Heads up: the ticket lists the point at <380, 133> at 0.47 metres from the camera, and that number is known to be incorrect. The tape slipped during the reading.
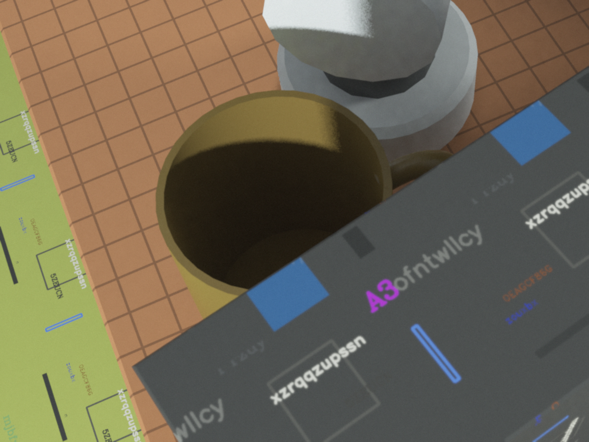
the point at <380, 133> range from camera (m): 0.46
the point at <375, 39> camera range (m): 0.407
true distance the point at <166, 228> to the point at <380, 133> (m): 0.14
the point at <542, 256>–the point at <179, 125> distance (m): 0.313
